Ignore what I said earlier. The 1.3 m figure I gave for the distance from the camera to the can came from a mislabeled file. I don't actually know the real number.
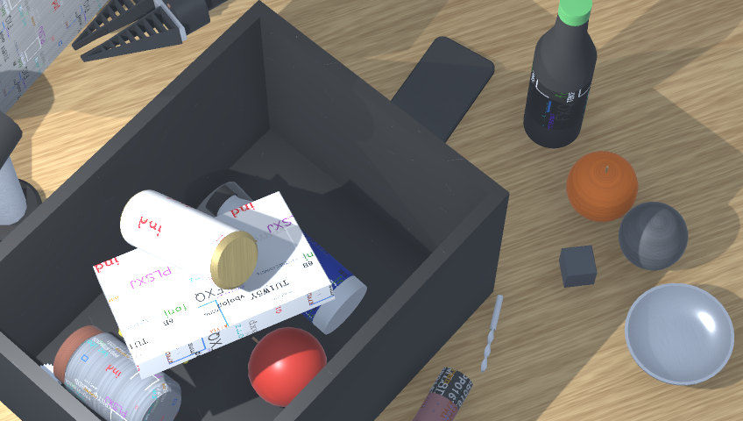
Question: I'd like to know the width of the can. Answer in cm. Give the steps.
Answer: Depth: about 160.5 cm
Edge pixels: (176, 266), (201, 212)
Apparent span = sqrt((201 - 176)^2 + (266 - 212)^2) = 60 px
Focal length: about 1850 px
Real span = depth * apparent span / focal length = 160.5 * 60 / 1850 = 5.2 cm
